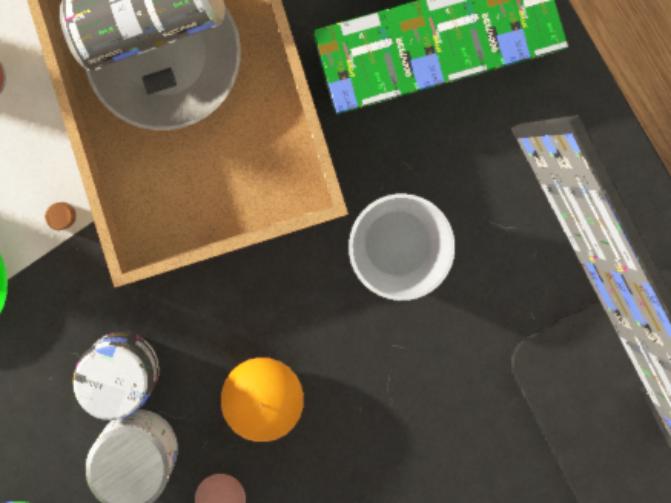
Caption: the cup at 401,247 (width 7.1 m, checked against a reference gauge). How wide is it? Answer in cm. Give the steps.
7.1 m can't be right, so I'll go by the picture.
Distance ≈ 170.5 cm
Edge pixels: (349, 247), (453, 247)
Size in the image = 453 - 349 = 104 px
Focal length ≈ 2060 px
Physical size = distance × size in the image / focal length = 170.5 × 104 / 2060 = 8.6 cm
